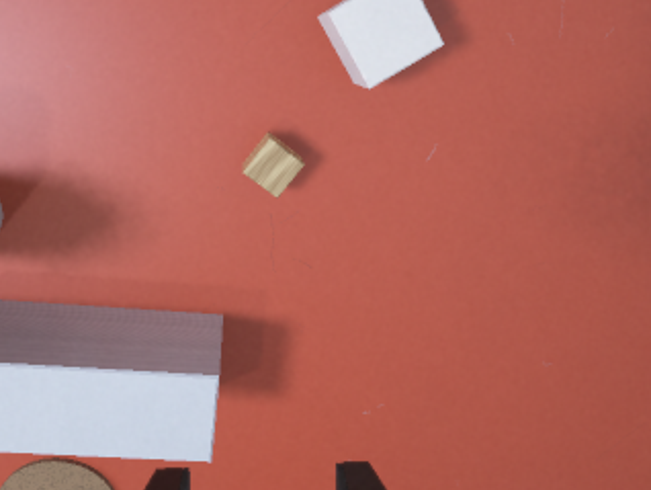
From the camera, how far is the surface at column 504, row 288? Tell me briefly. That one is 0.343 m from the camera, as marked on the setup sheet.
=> From what you told me, 0.343 m.
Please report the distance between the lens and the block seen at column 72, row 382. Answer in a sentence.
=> The camera is 0.255 m from the block seen at column 72, row 382.
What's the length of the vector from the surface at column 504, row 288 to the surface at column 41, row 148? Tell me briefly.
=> 0.266 m
